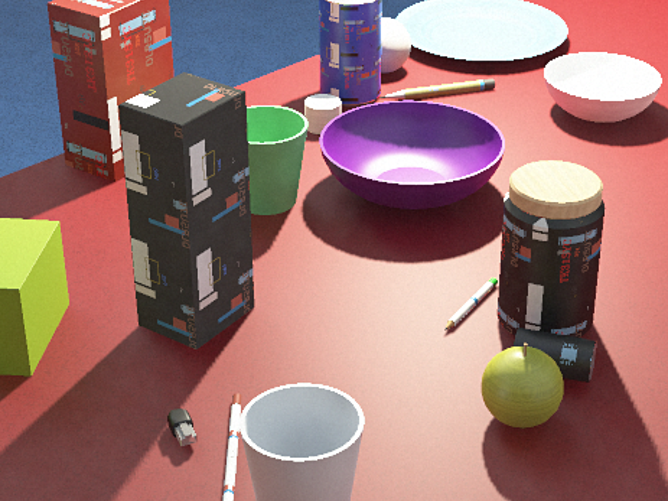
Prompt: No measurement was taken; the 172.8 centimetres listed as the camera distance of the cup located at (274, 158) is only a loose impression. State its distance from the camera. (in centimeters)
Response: 126

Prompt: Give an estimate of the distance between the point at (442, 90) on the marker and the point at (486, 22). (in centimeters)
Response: 21.8

